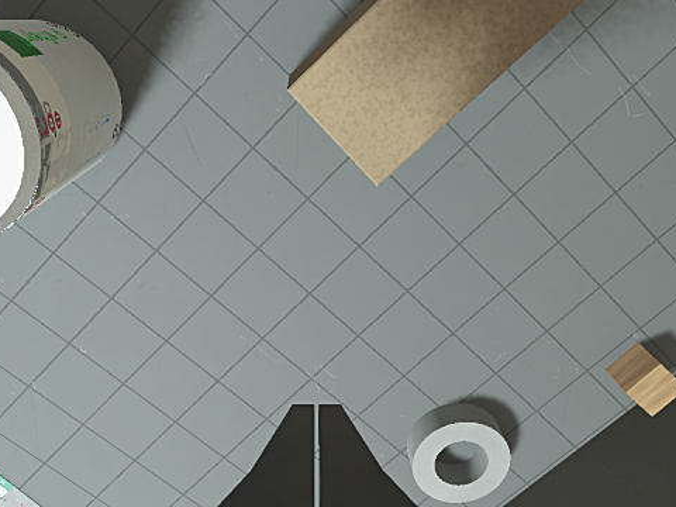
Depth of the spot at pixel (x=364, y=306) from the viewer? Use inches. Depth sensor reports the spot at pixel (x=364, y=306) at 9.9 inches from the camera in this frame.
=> 9.9 inches
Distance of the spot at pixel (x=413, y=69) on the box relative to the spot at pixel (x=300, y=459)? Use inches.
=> 4.4 inches
